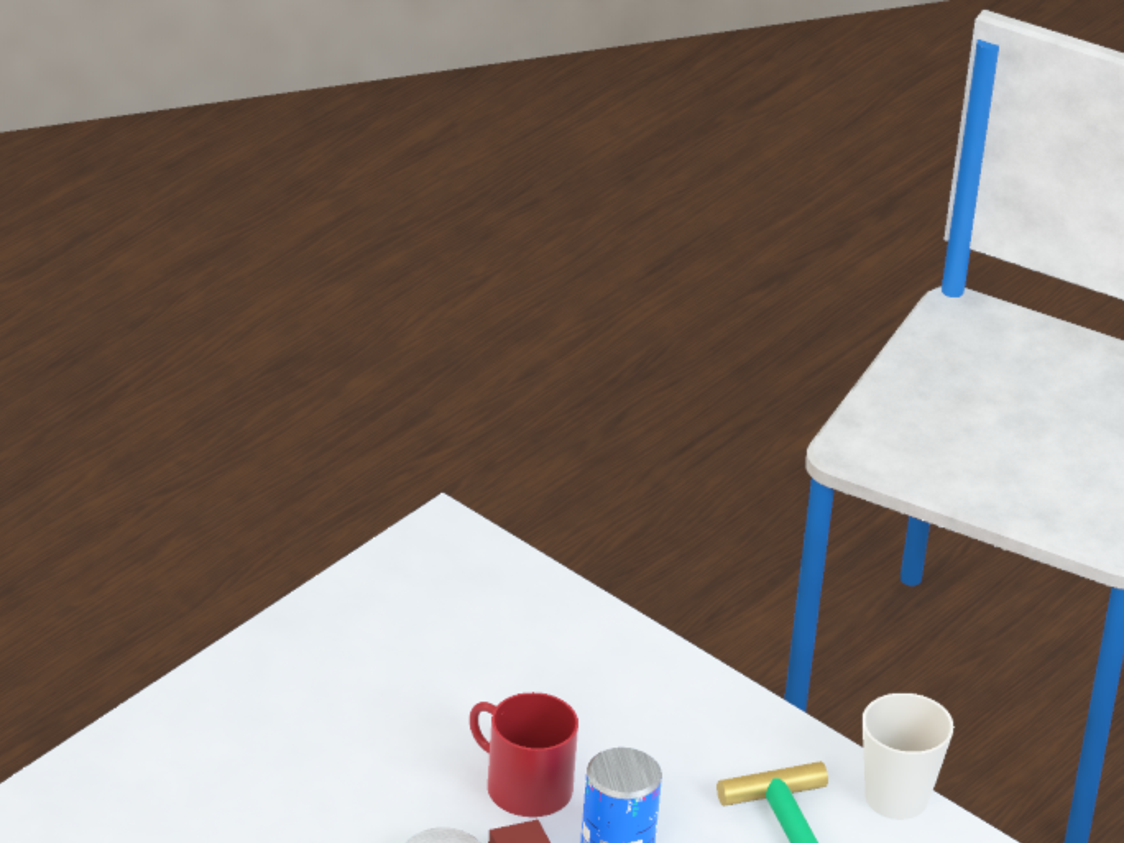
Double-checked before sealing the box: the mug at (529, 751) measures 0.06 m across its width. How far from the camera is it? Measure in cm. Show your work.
Actual span = 6.0 cm (as stated)
Opposite edges: (488, 754), (575, 754)
Apparent span = 575 - 488 = 87 px
Focal length ≈ 4530 px
Distance from the camera = focal length · actual span / apparent span = 4530 · 6.0 / 87 = 312.4 cm
